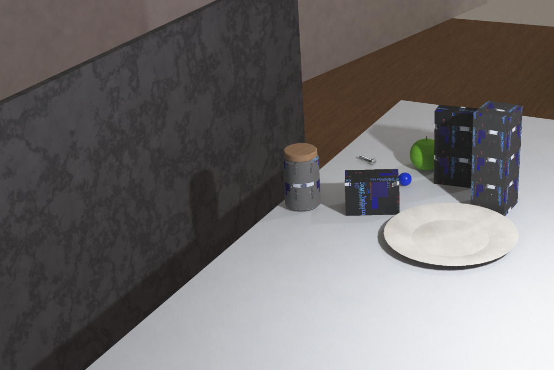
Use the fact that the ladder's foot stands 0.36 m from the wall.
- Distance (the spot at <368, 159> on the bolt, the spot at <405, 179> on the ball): 0.16 m
